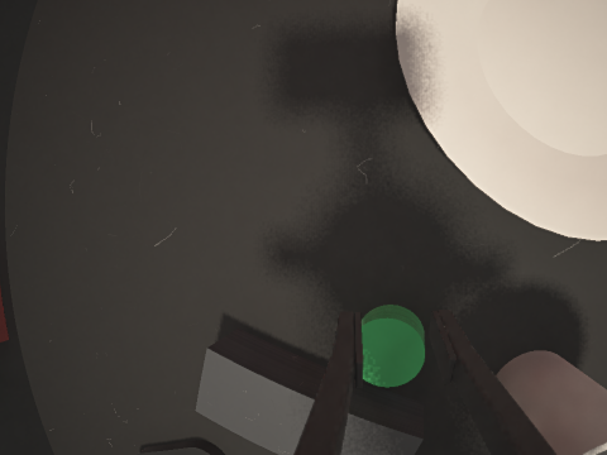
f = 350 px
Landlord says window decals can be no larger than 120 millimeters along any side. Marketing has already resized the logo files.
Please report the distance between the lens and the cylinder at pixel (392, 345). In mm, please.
151 mm
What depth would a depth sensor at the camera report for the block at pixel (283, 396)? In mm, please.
158 mm
